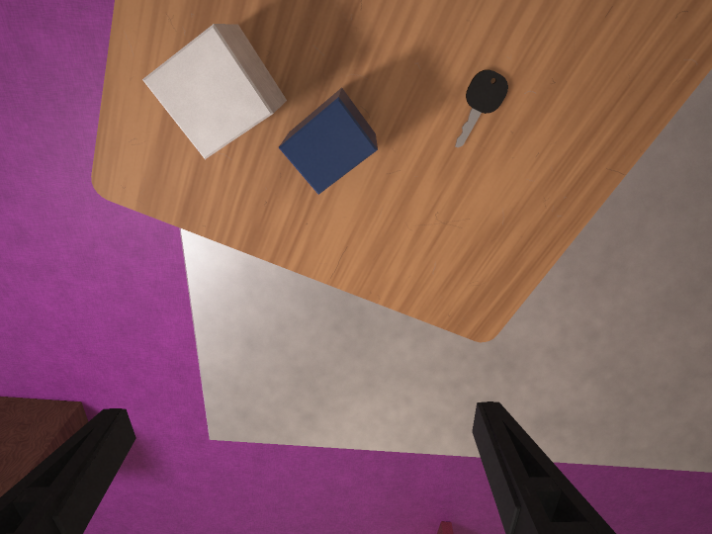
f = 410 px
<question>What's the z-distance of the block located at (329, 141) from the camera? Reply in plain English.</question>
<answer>The range from the camera to the block located at (329, 141) is 27 centimeters.</answer>
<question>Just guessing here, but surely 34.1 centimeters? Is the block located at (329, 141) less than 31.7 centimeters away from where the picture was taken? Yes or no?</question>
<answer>yes</answer>
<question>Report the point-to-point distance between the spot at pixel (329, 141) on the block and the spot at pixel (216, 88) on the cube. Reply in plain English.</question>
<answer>Between the spot at pixel (329, 141) on the block and the spot at pixel (216, 88) on the cube, the distance is 7.5 centimeters.</answer>
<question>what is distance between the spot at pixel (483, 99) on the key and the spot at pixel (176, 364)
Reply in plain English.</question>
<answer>Between the spot at pixel (483, 99) on the key and the spot at pixel (176, 364), the distance is 131.8 centimeters.</answer>
